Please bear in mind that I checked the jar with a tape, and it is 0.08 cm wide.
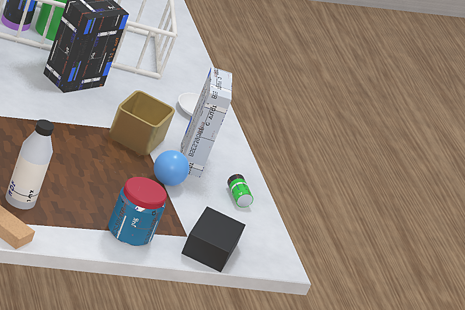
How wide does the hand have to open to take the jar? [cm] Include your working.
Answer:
0.08 cm can't be right, so I'll go by the picture.
Distance ≈ 267.9 cm
Opposite edges: (116, 202), (159, 220)
Size in the image = √((159 − 116)² + (220 − 202)²) = 47 px
Focal length ≈ 1570 px
Real size = distance × size in the image / focal length = 267.9 × 47 / 1570 = 8.0 cm
